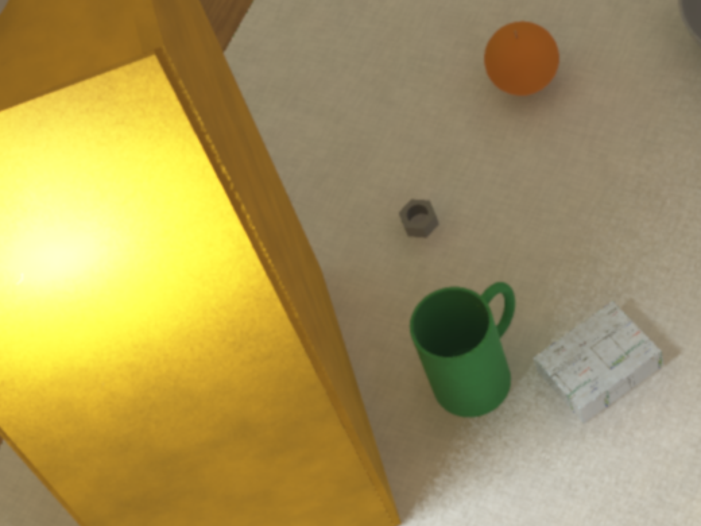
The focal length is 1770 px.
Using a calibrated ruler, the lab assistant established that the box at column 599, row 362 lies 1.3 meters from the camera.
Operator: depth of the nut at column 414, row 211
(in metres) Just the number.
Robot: 1.421
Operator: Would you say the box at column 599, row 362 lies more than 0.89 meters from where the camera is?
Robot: Yes.
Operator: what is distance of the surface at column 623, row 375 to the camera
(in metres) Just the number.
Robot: 1.291
